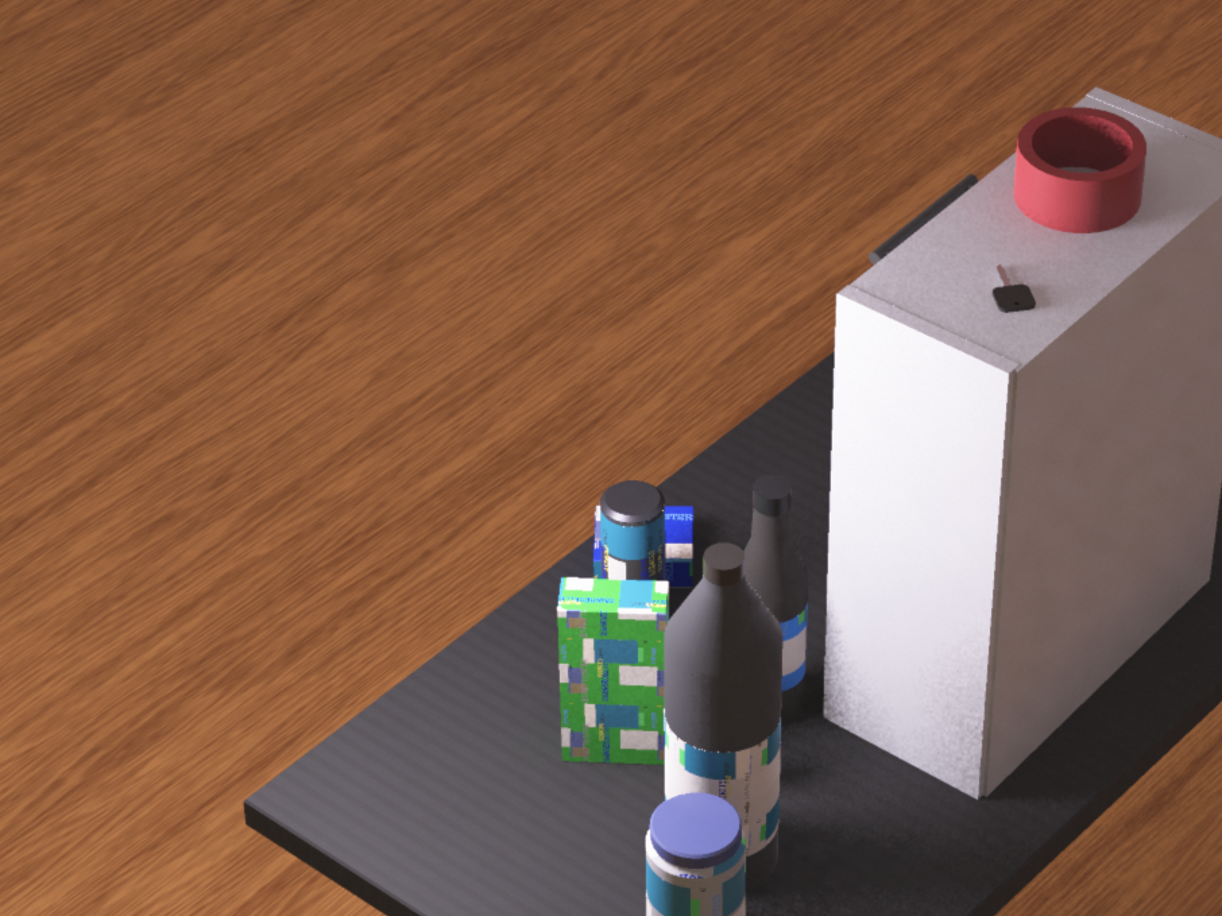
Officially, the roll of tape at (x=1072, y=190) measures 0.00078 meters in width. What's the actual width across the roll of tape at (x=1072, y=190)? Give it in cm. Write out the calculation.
0.00078 meters can't be right, so I'll go by the picture.
Distance ≈ 277.1 cm
Opposite edges: (1016, 165), (1143, 175)
Size in pixels = √((1143 − 1016)² + (175 − 165)²) = 127 px
Focal length ≈ 3700 px
Actual size = distance × size in pixels / focal length = 277.1 × 127 / 3700 = 9.5 cm
